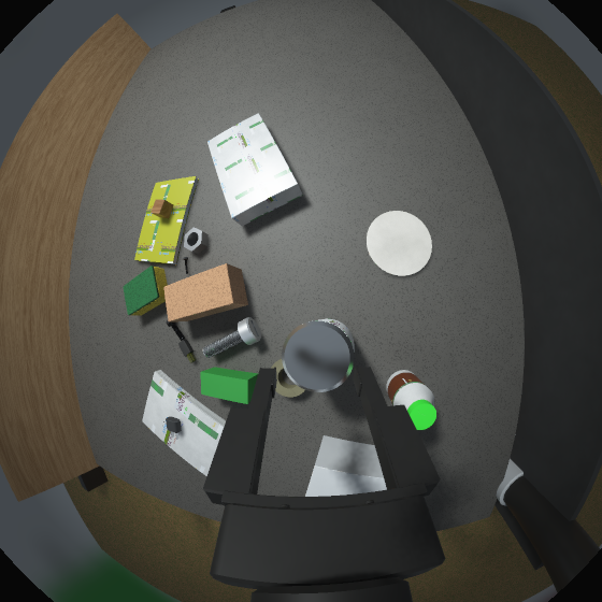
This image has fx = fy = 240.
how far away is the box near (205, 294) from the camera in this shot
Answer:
around 0.331 meters
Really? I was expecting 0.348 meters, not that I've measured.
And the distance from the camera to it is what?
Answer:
around 0.331 meters
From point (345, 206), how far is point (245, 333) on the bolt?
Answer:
around 0.239 meters
